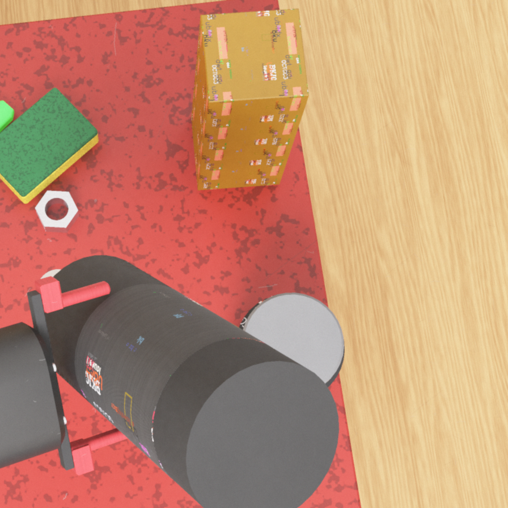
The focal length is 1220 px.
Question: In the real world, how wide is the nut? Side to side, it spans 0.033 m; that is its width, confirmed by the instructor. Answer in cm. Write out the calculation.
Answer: Actual size ≈ 3.3 cm (given)
There's nothing to calculate: the width is 3.3 cm.
